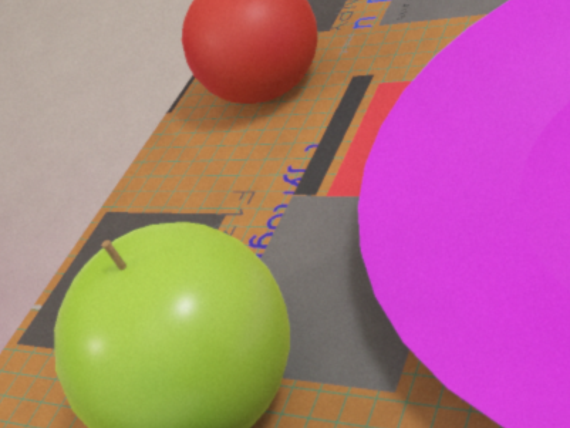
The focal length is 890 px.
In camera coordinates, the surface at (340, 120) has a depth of 0.381 m.
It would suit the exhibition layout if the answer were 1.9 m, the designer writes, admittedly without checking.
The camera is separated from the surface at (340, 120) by 0.381 m.
